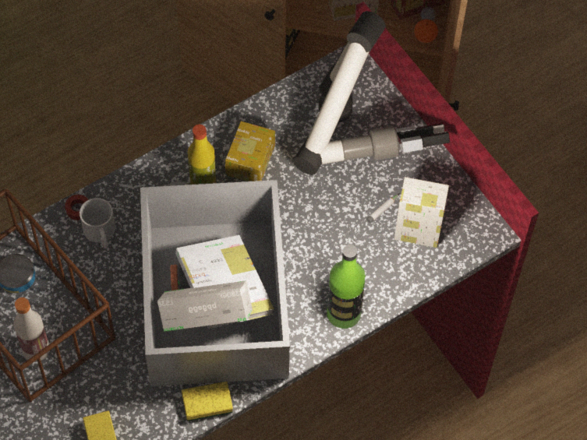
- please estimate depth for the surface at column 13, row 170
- 4.9 m
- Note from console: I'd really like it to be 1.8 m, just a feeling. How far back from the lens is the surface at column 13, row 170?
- 4.9 m
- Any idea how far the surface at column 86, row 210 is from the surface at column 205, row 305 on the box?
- 0.4 m
